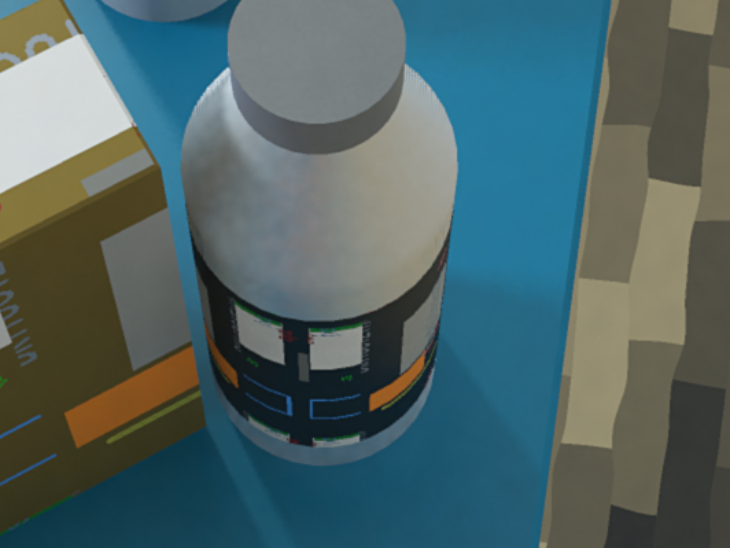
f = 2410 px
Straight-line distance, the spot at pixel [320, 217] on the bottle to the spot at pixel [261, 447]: 5.3 inches.
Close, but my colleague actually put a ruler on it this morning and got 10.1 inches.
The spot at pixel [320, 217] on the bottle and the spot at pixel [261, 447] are 10.1 inches apart.
